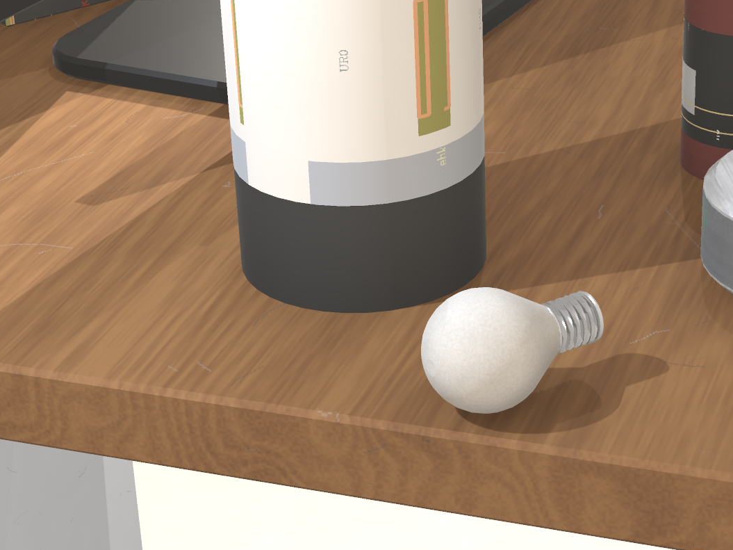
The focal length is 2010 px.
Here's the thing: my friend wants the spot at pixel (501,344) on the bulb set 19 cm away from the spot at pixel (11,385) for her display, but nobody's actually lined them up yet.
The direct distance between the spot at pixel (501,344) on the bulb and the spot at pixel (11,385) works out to 17.1 cm.
